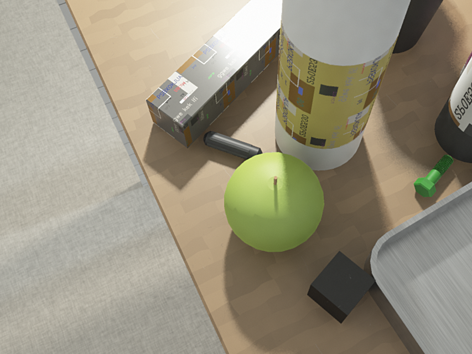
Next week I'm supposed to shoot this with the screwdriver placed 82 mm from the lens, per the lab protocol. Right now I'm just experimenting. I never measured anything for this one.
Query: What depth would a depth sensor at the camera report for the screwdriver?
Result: ~470 mm
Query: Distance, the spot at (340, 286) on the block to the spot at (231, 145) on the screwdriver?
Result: ~150 mm
